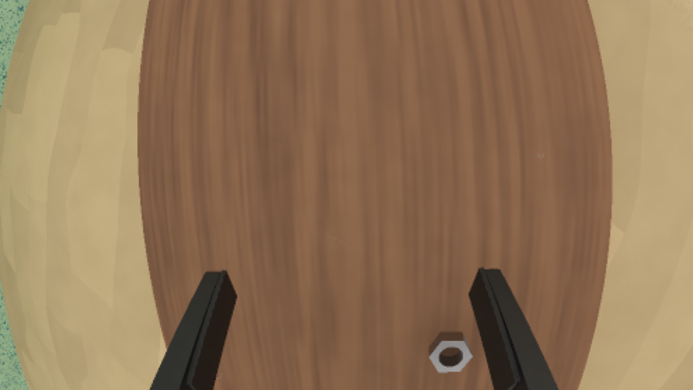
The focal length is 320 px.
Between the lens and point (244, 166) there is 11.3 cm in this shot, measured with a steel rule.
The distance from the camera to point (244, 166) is 11.3 cm.
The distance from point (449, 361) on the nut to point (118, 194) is 16.6 cm.
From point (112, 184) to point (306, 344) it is 12.3 cm.
